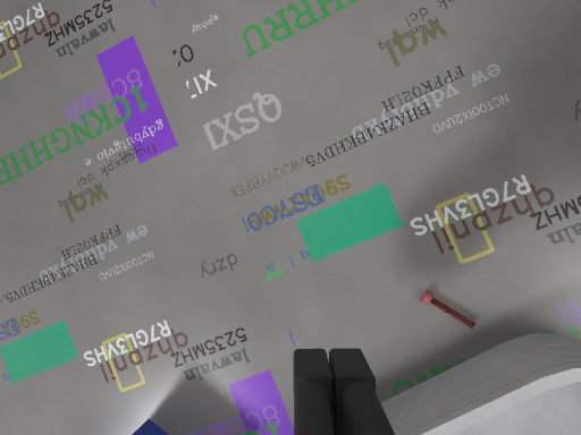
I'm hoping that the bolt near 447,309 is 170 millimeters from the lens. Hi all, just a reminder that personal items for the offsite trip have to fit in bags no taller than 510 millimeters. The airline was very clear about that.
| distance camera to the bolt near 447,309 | 172 millimeters |
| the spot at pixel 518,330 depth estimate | 171 millimeters |
